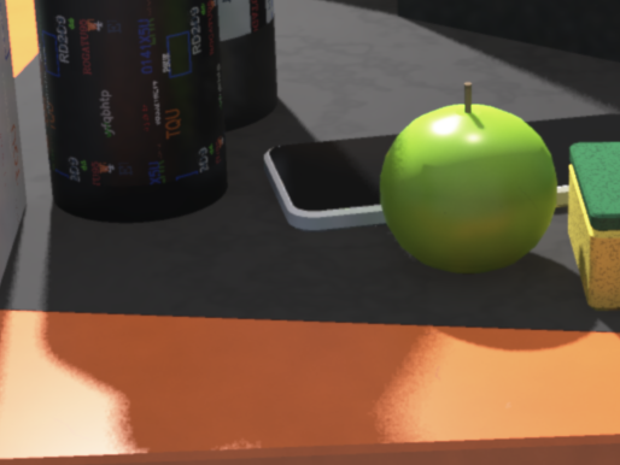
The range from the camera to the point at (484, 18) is 35 inches.
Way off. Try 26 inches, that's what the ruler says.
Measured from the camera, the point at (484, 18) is 26 inches away.
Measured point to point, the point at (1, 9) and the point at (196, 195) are 2.9 inches apart.
